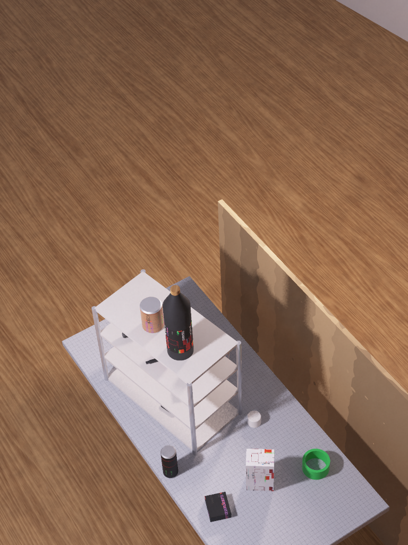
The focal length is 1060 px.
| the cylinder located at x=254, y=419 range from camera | 3.77 metres |
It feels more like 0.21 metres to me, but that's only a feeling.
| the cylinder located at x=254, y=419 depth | 3.77 metres |
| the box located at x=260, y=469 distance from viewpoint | 3.52 metres |
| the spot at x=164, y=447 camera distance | 3.6 metres |
